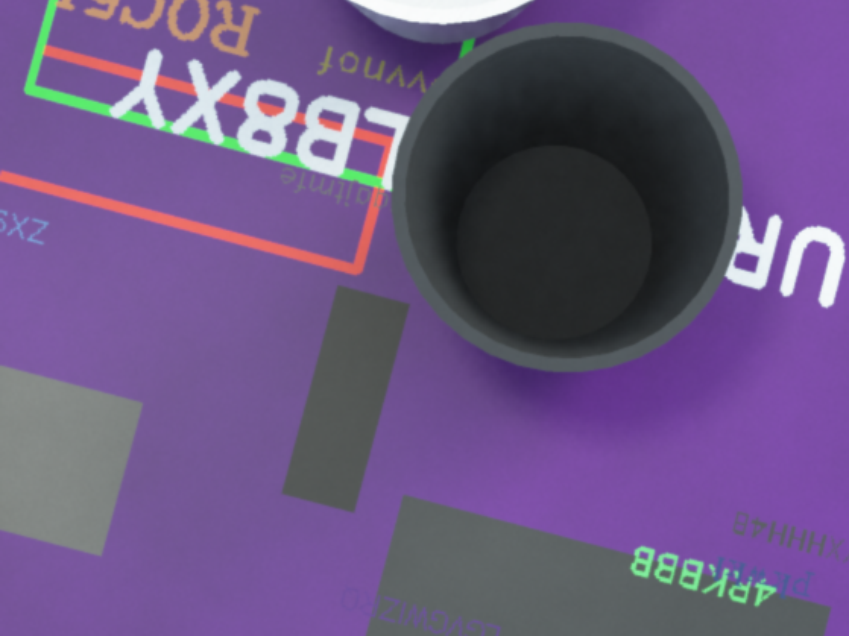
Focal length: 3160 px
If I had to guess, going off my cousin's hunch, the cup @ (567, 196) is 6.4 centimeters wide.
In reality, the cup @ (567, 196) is 7.6 centimeters wide.
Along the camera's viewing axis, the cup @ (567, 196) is 76.8 centimeters out.
